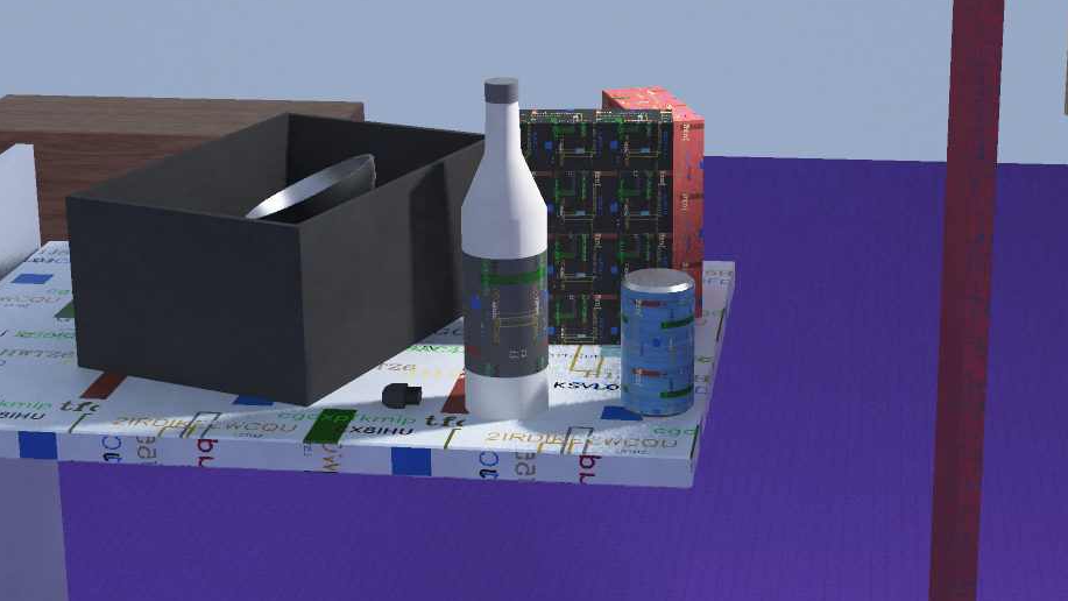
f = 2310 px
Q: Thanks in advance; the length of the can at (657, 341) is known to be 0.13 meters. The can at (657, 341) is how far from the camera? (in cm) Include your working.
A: Physical size ≈ 13.0 cm (as stated)
Endpoints: (658, 268), (658, 416)
Size in the image = 416 - 268 = 148 px
Distance from the camera = focal length × physical size / size in the image = 2310 × 13.0 / 148 = 202.9 cm
